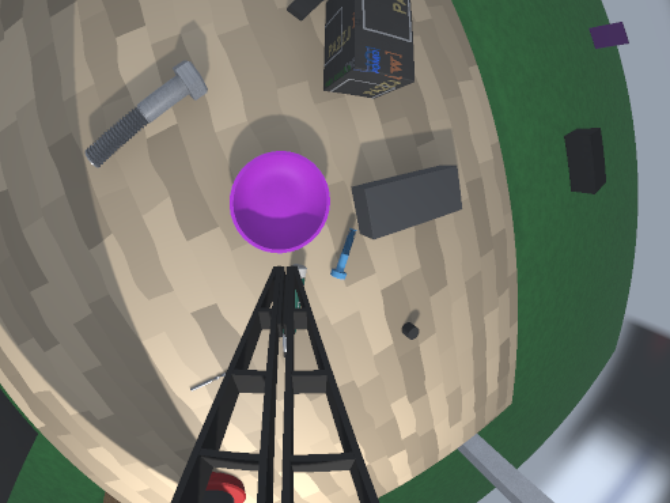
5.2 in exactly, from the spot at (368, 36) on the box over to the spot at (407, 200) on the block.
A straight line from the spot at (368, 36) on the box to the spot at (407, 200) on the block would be 5.2 in long.
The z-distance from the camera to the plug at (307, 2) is 7.5 in.
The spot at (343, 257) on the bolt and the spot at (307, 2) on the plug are 8.6 in apart.
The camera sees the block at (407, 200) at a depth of 9.7 in.
